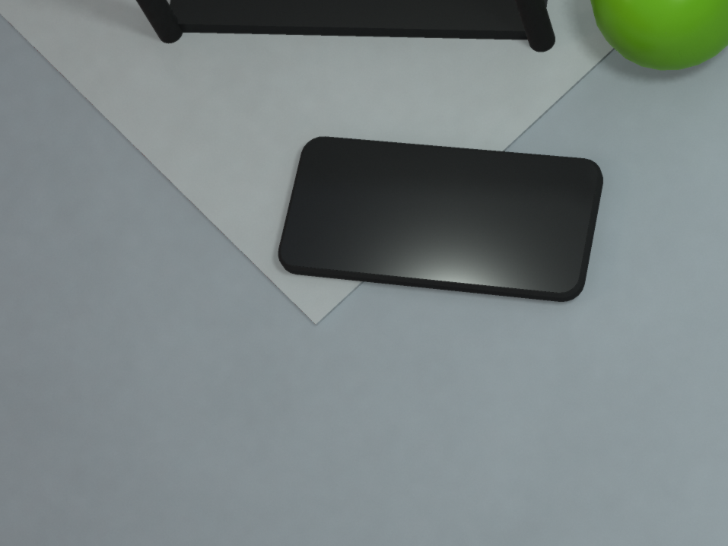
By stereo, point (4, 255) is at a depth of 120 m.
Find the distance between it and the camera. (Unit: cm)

That 120 m doesn't fit this picture. I'd estimate 119 centimetres.

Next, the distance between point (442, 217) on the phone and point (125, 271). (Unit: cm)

around 17 centimetres

